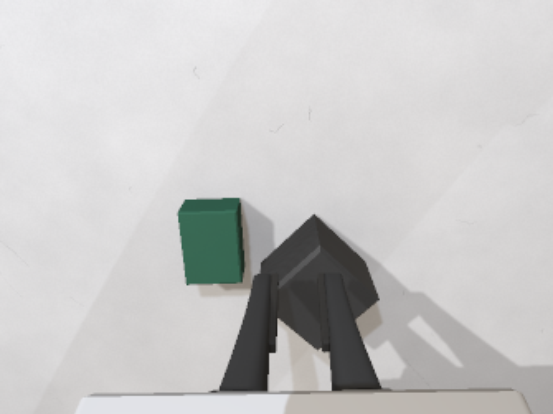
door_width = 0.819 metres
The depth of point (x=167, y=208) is 0.179 metres.
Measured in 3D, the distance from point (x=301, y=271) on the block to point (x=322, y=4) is 0.095 metres.
